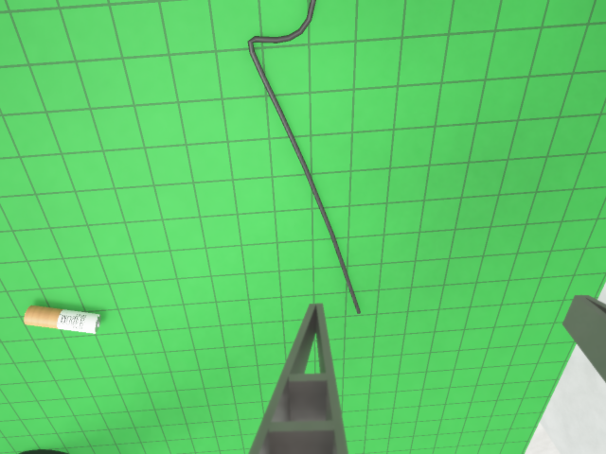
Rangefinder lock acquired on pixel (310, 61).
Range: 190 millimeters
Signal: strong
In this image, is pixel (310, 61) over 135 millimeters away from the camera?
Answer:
Yes
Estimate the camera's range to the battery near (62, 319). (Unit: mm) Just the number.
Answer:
244
